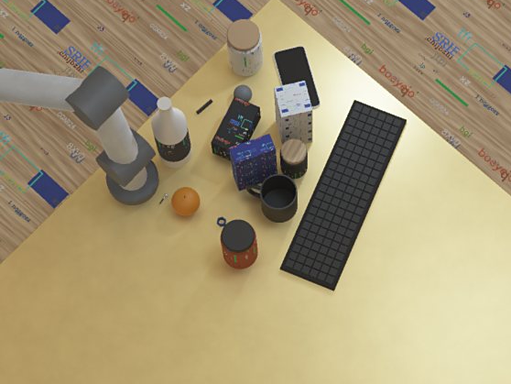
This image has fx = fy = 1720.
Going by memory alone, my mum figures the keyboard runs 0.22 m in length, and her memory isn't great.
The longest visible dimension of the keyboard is 0.43 m.
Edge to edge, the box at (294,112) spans 0.08 m.
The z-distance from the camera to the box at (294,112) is 3.71 m.
